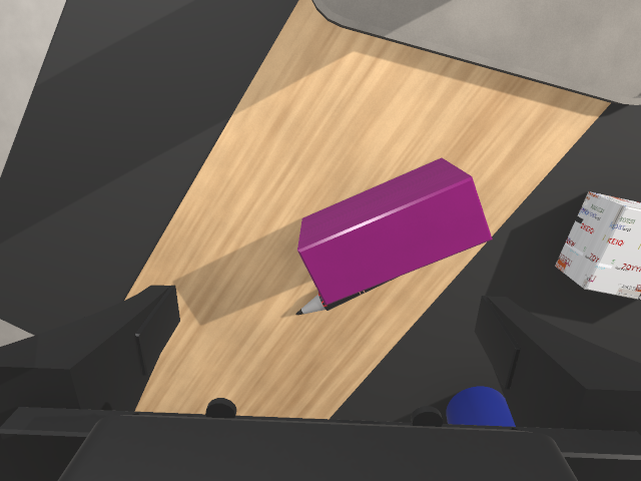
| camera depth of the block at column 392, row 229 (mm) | 234 |
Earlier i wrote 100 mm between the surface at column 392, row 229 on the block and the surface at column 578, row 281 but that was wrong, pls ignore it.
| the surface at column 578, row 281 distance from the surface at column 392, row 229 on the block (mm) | 151 |
